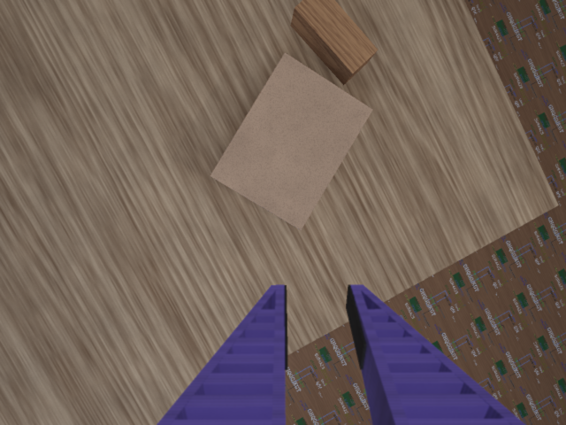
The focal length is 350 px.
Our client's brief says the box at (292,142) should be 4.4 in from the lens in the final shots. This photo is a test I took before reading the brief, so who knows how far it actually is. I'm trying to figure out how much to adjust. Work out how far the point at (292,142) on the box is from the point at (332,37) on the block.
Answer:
4.7 in
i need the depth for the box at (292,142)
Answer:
14.5 in
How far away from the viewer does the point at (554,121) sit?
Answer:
53 in
